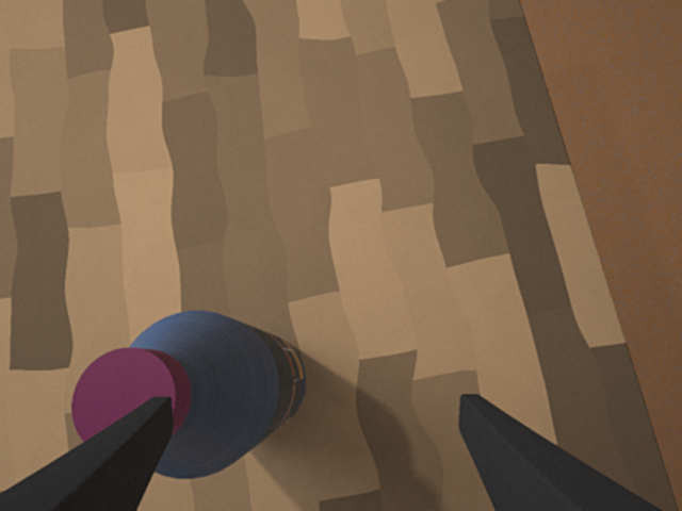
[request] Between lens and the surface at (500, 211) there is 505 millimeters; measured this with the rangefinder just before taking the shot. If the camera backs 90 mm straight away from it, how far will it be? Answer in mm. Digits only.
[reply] 595
